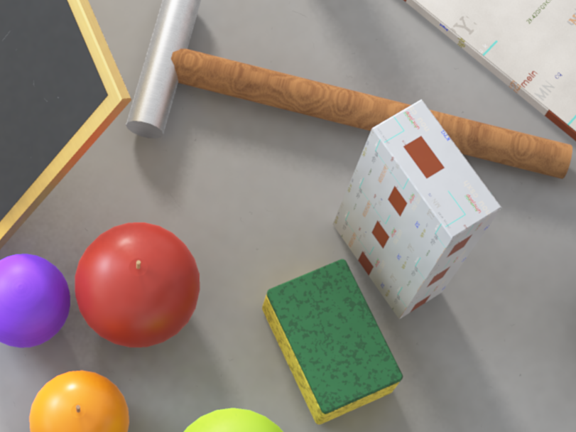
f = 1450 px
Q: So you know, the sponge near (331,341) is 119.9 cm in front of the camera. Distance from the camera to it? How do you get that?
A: Depth = 119.9 cm (from the question)
No estimate is needed, so the answer is 119.9 cm.
